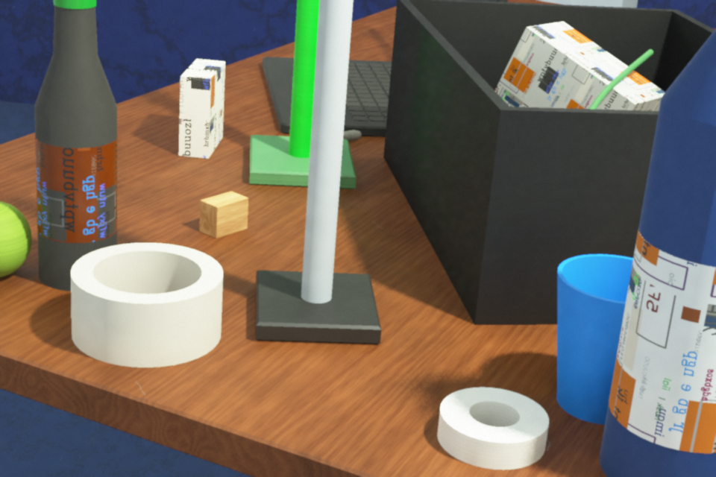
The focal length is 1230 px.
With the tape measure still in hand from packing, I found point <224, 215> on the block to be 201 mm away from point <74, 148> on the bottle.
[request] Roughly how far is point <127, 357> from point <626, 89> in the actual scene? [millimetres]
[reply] 569
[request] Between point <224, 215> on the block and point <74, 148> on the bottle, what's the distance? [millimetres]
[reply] 201
